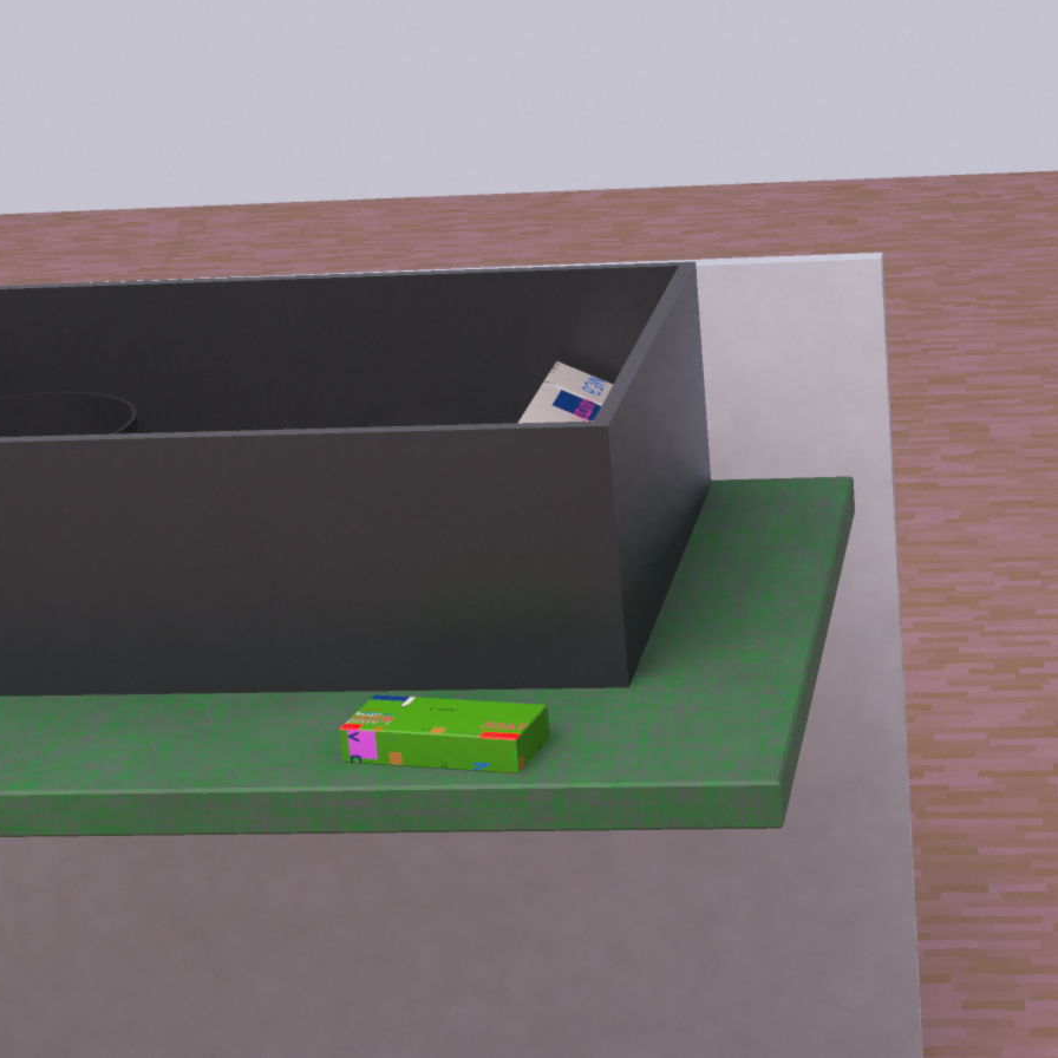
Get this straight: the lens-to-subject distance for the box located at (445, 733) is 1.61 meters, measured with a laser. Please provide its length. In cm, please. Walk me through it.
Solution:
Depth ≈ 161.0 cm (your figure)
Edge pixels: (340, 728), (547, 739)
Size in the image = √((547 - 340)² + (739 - 728)²) = 207 px
Focal length ≈ 3110 px
Physical size = depth × size in the image / focal length = 161.0 × 207 / 3110 = 10.7 cm
